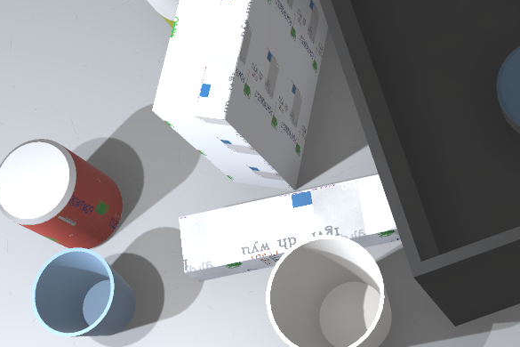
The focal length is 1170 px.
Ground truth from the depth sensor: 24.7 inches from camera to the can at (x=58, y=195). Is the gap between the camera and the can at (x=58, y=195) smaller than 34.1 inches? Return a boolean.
True
